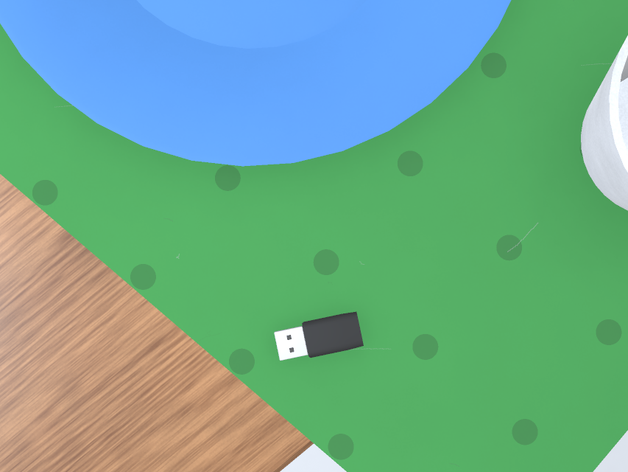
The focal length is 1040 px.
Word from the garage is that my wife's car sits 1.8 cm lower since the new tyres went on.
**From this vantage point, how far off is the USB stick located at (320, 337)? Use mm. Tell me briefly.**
Along the camera's viewing axis, the USB stick located at (320, 337) is 427 mm out.

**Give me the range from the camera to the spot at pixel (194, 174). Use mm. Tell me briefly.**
Relative to the camera, the spot at pixel (194, 174) sits at a depth of 437 mm.

